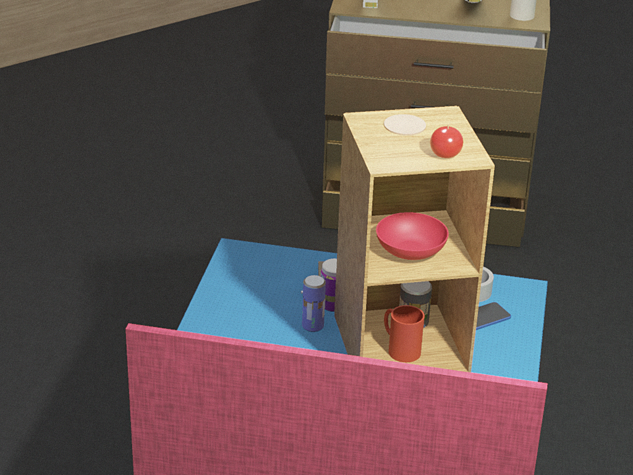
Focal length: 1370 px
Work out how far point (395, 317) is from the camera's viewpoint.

10.5 feet

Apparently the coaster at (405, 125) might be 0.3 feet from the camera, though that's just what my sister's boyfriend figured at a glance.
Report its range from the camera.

9.9 feet

